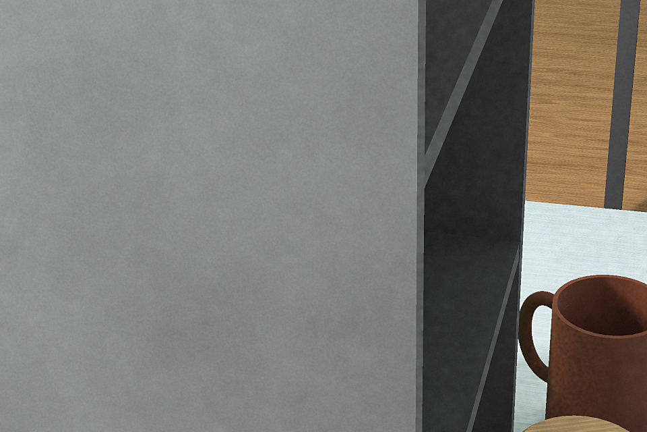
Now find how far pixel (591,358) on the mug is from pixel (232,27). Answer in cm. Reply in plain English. That's roughly 53 centimetres.
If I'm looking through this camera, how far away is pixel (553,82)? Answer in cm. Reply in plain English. Close to 368 centimetres.
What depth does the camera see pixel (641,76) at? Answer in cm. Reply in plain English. The depth is 370 centimetres.
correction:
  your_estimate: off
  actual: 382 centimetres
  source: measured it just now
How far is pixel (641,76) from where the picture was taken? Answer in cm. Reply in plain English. I'll go with the given 382 centimetres.
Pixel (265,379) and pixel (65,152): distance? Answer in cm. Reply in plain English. Straight line: 11 centimetres.
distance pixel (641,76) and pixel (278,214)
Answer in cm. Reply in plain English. It comes to 346 centimetres.
